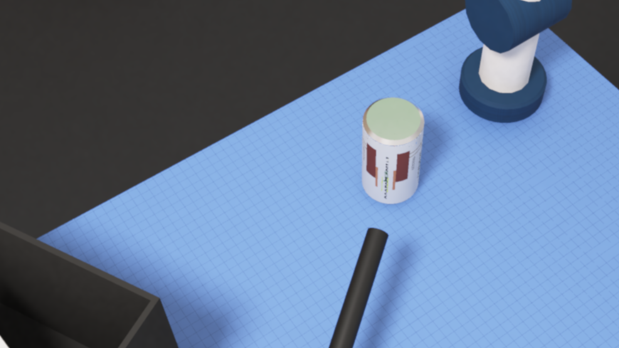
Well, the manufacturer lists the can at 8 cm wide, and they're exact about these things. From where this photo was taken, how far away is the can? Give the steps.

Physical size ≈ 8.0 cm (given)
Endpoints: (362, 150), (421, 151)
Size in pixels = √((421 − 362)² + (151 − 150)²) = 59 px
Focal length ≈ 920 px
Depth = focal length × physical size ÷ size in pixels = 920 × 8.0 ÷ 59 = 124.7 cm
